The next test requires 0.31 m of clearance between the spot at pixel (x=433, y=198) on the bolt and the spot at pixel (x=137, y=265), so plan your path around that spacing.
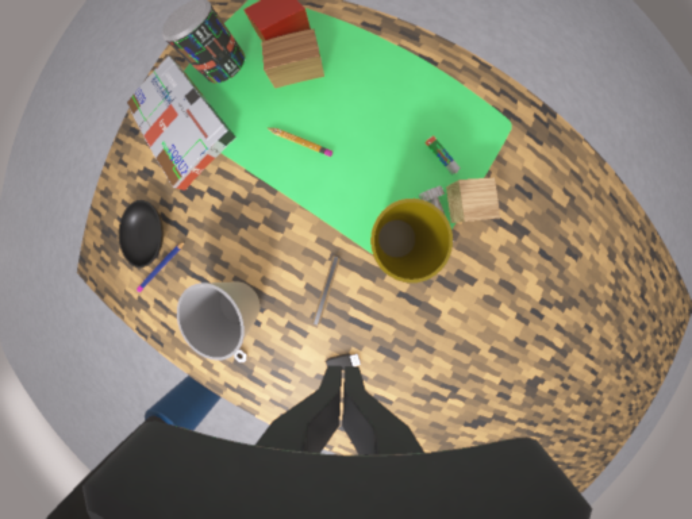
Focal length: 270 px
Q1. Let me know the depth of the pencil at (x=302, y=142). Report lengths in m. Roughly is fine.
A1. 0.3

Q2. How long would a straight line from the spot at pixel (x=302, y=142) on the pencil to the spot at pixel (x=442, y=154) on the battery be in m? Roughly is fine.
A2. 0.16

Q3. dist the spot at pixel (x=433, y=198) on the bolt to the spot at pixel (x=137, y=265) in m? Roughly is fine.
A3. 0.4

